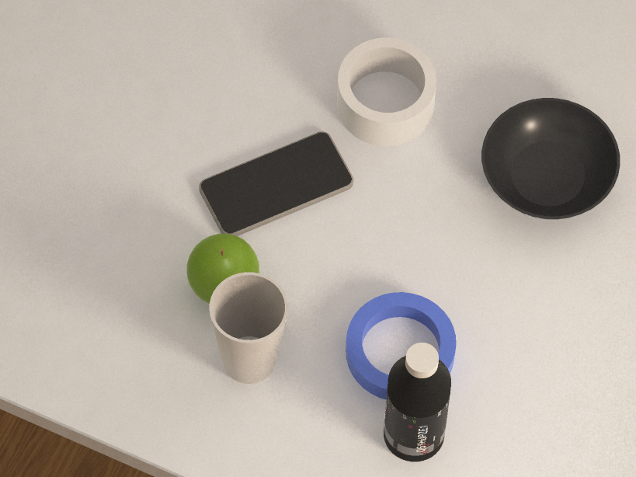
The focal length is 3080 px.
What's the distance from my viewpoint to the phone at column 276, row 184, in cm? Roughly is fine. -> Its depth is about 307 centimeters.
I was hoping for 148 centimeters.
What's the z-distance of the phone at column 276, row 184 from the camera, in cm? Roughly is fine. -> About 307 centimeters.
